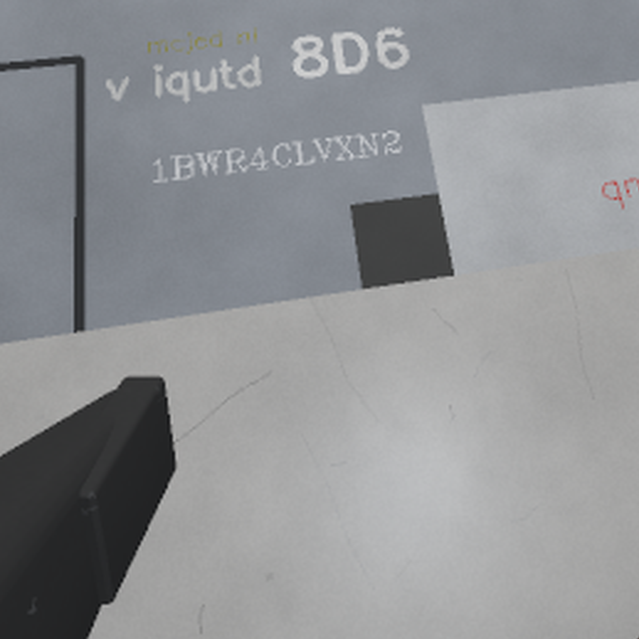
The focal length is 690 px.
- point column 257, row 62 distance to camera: 20.4 centimeters
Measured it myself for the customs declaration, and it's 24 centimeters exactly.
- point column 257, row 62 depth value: 24 centimeters
